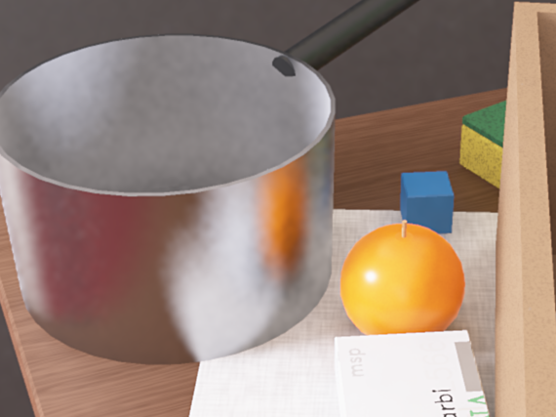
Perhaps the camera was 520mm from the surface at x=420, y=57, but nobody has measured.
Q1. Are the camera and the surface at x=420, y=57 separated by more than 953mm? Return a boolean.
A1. true

